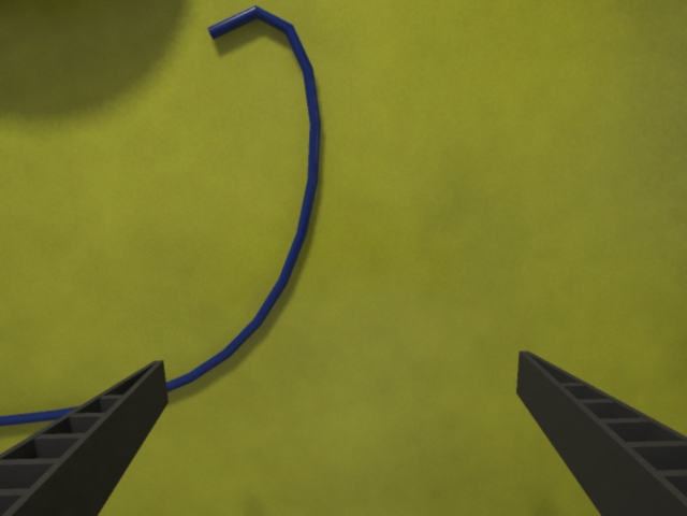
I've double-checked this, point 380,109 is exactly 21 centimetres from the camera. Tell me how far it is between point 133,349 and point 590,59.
27 centimetres
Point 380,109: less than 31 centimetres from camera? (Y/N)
Y
